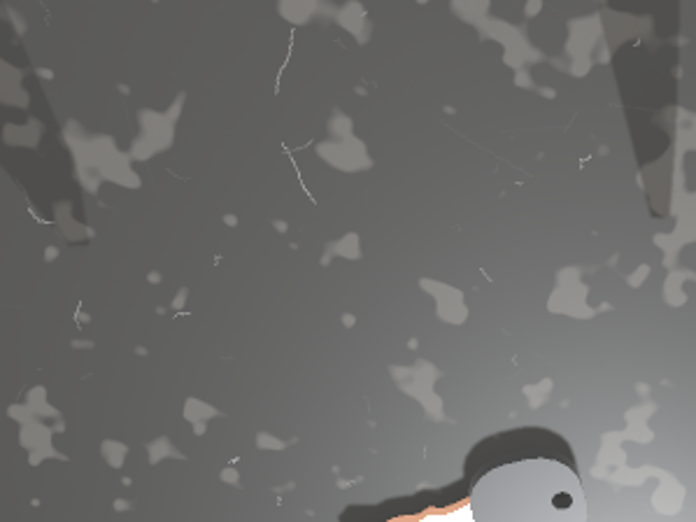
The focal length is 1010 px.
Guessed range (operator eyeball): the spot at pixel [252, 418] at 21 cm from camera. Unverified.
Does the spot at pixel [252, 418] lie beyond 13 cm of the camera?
yes
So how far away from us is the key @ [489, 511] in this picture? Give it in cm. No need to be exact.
19
